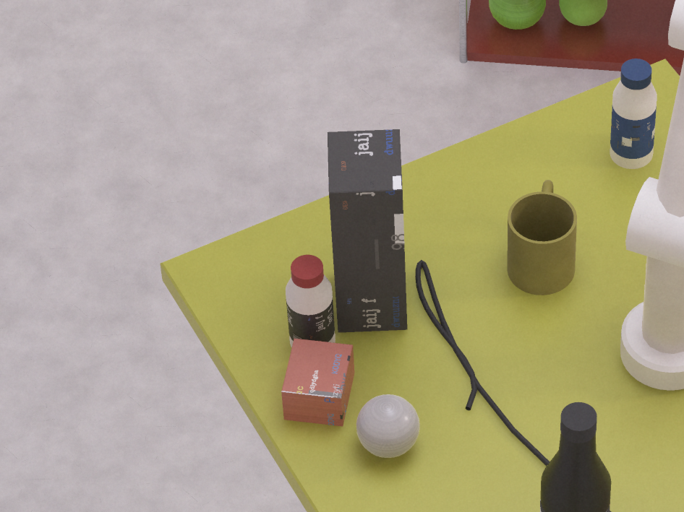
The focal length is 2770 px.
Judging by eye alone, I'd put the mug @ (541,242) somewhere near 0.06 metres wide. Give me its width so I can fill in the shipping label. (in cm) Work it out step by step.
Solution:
Distance ≈ 262.2 cm
Endpoints: (507, 237), (575, 237)
Size in the image = 575 − 507 = 68 px
True size = distance × size in the image ÷ focal length = 262.2 × 68 ÷ 2770 = 6.4 cm
